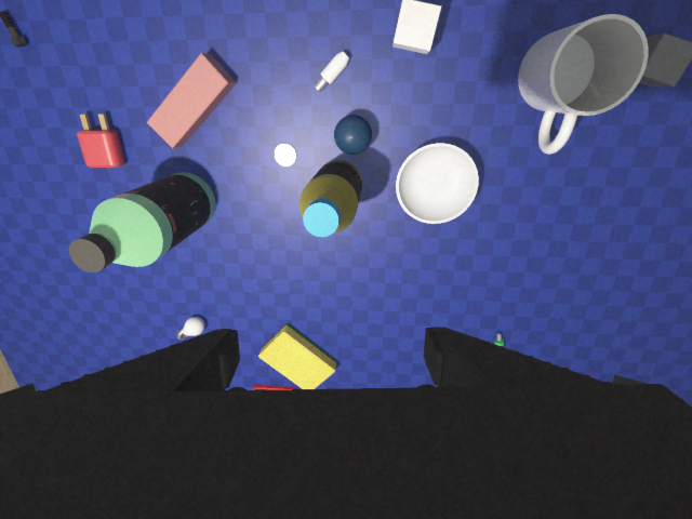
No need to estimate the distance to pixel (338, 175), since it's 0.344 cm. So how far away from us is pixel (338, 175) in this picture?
It looks closer to 0.344 m, so I'd double-check that 0.344 cm.
